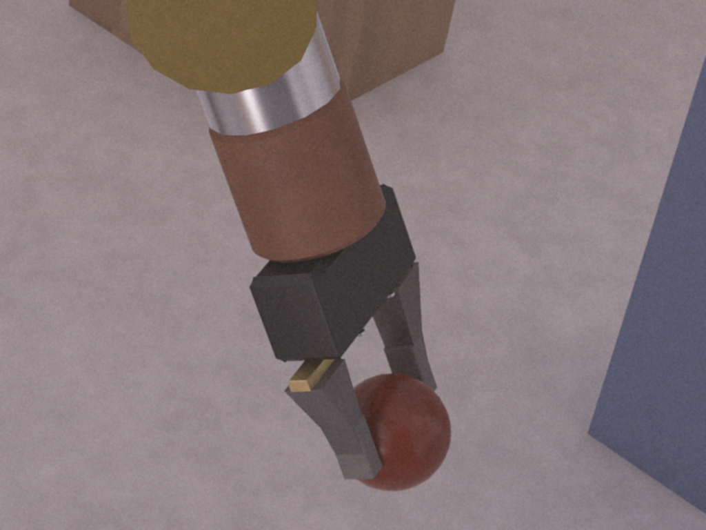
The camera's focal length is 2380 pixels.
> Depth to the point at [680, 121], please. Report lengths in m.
3.791m
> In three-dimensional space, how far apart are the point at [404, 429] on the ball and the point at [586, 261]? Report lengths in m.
2.366m
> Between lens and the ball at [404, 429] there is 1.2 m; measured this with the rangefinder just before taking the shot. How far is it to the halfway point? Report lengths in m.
0.6m
